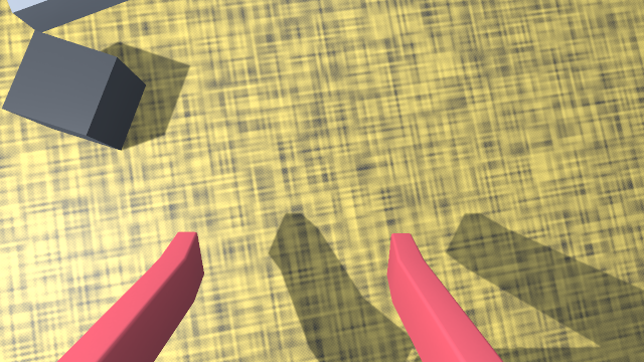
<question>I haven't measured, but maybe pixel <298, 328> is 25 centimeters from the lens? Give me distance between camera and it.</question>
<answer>21.9 centimeters.</answer>
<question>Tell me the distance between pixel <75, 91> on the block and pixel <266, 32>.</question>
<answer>10.2 centimeters.</answer>
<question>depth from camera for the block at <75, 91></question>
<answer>18.6 centimeters.</answer>
